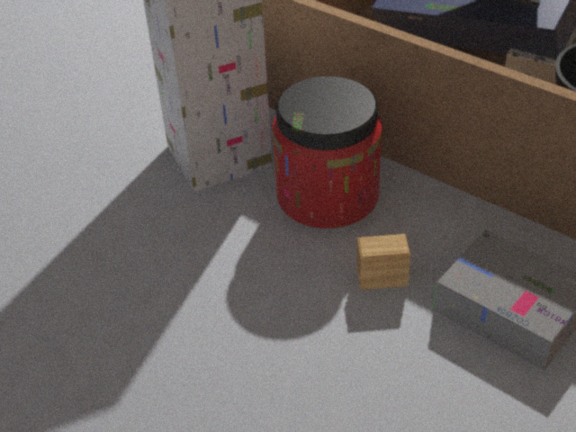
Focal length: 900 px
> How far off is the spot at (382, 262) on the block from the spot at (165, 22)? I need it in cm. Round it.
Roughly 23 centimeters
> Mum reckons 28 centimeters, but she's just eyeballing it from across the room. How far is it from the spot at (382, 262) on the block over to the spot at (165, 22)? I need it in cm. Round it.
Roughly 23 centimeters
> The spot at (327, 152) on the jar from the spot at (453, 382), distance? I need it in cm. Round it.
Roughly 18 centimeters
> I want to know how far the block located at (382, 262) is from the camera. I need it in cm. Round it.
Roughly 63 centimeters
